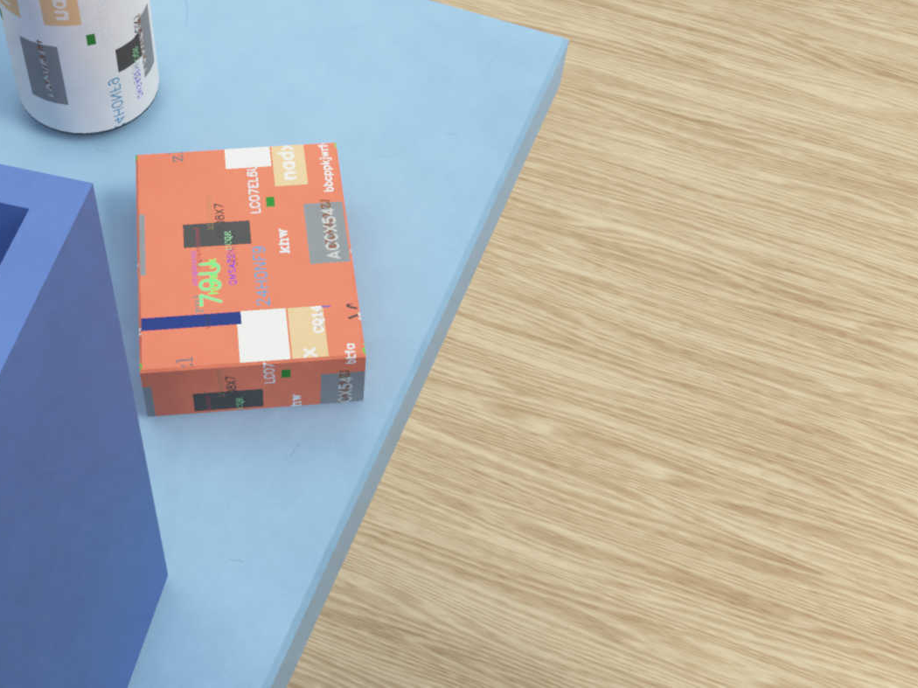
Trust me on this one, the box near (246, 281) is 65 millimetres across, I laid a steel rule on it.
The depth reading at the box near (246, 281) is 400 millimetres.
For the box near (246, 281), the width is 65 millimetres.
